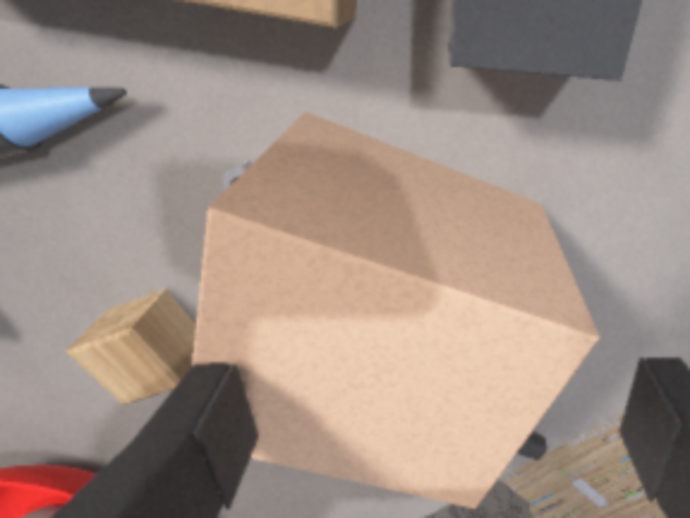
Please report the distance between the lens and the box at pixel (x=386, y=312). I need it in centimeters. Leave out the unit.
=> 9.6
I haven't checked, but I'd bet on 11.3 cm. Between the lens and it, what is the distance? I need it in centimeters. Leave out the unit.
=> 9.6
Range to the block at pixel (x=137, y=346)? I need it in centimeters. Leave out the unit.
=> 17.7
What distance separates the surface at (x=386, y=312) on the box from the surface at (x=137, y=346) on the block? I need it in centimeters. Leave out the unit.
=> 11.3
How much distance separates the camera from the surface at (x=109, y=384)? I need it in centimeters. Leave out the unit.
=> 18.8
